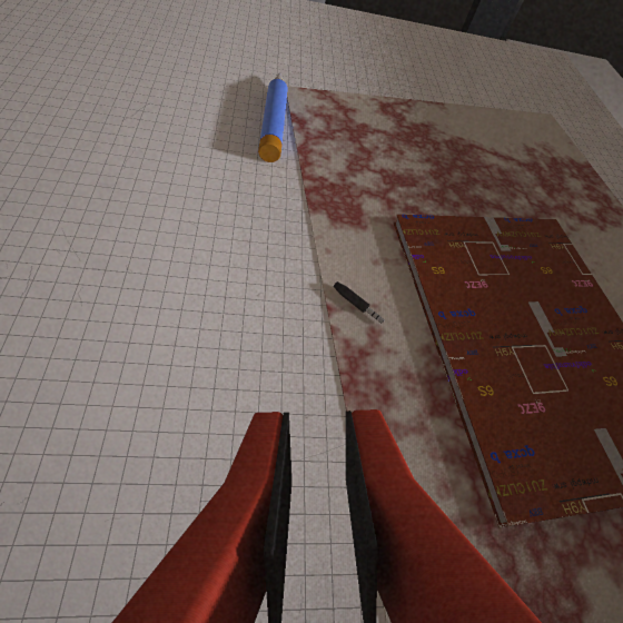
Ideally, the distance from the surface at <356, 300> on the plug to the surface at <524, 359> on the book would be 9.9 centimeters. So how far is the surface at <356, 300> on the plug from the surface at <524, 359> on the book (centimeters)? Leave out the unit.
11.5
